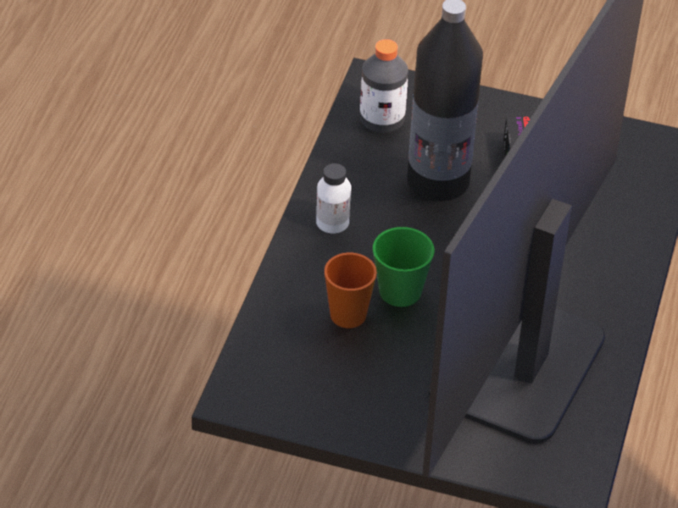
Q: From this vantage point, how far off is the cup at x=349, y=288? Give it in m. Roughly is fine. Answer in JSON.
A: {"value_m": 2.7}
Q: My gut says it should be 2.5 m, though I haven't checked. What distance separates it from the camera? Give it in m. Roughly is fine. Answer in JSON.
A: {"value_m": 2.7}
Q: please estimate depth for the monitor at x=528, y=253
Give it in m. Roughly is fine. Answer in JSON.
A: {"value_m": 2.5}
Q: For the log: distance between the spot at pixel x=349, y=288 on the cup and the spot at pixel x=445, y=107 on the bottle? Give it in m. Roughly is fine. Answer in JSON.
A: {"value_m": 0.3}
